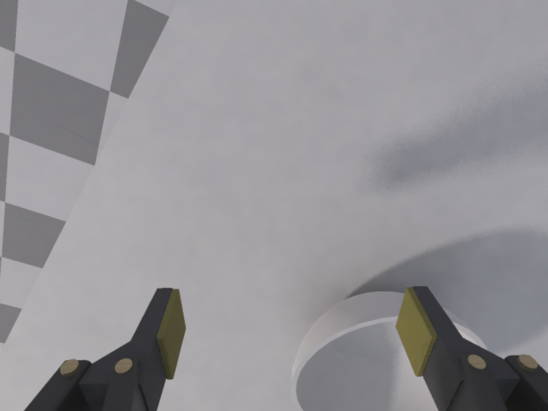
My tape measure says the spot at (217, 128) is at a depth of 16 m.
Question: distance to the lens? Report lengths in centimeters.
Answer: It looks closer to 15.6cm, so I'd double-check that 16 m.

